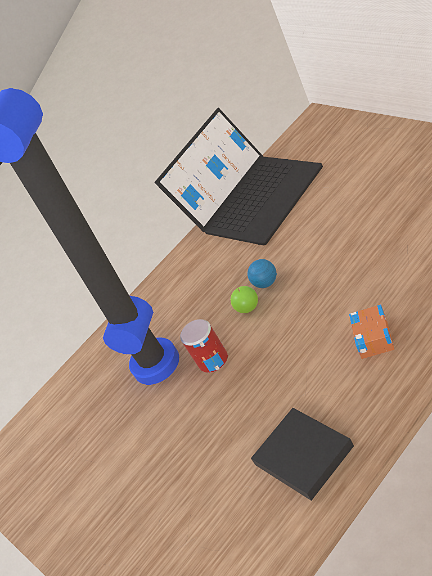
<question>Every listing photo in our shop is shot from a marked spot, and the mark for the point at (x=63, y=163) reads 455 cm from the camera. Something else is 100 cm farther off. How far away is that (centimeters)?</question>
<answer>That would be 555 cm.</answer>
